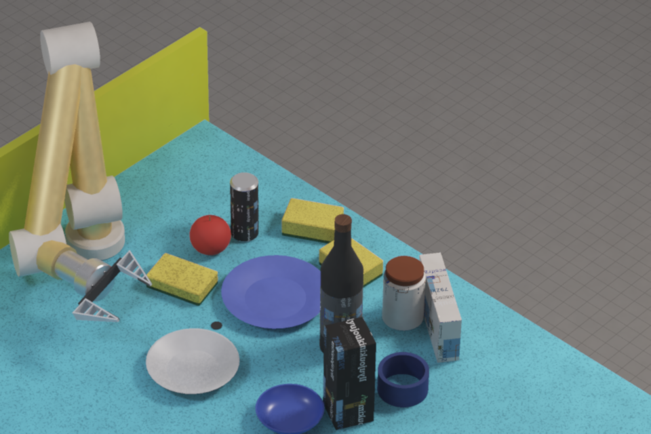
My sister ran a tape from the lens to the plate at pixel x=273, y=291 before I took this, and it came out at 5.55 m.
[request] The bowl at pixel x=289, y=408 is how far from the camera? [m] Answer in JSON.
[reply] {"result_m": 5.28}
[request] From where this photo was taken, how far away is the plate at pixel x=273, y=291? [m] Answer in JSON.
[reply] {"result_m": 5.55}
